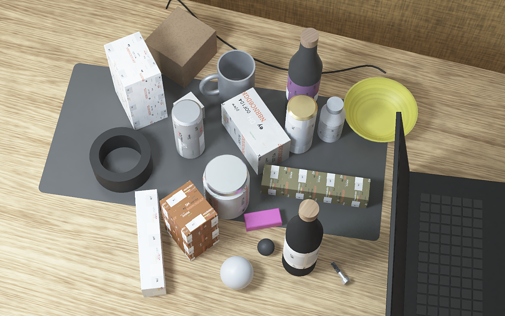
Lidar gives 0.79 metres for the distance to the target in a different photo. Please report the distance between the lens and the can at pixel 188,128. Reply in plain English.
1.42 metres, roughly.
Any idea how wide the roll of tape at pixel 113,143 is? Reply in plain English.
0.11 metres
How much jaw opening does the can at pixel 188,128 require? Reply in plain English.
Around 0.05 metres across.
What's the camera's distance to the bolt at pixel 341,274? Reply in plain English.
It's about 1.42 metres away.
